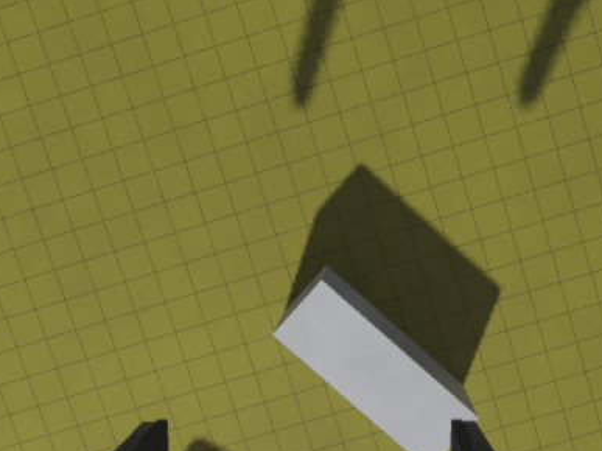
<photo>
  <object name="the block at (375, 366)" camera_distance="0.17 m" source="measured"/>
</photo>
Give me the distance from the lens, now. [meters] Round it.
0.17
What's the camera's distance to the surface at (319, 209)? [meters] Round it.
0.19
